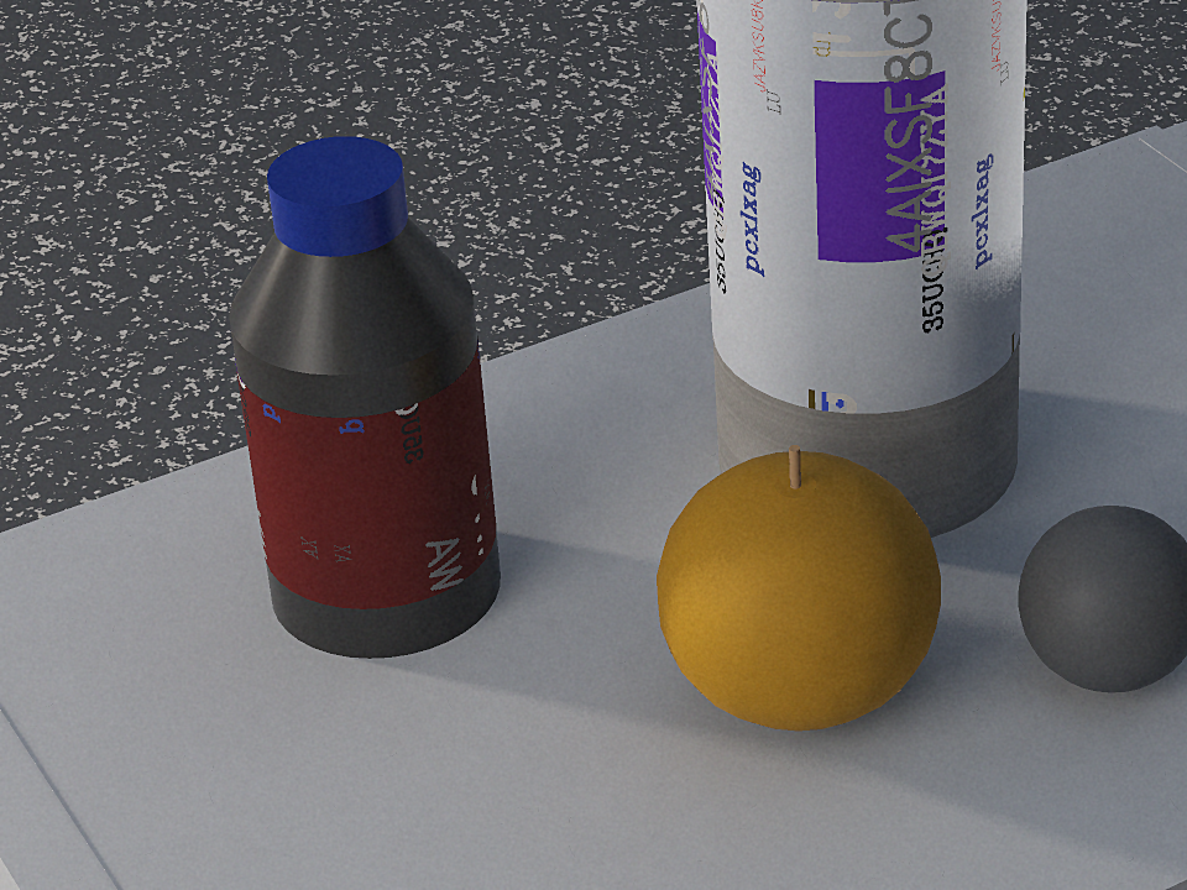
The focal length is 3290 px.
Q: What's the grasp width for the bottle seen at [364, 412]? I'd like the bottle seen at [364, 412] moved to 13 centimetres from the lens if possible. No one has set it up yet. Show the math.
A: Distance ≈ 75.0 cm
Edges: (243, 413), (481, 380)
Apparent size = √((481 − 243)² + (413 − 380)²) = 240 px
True size = distance × apparent size / focal length = 75.0 × 240 / 3290 = 5.5 cm
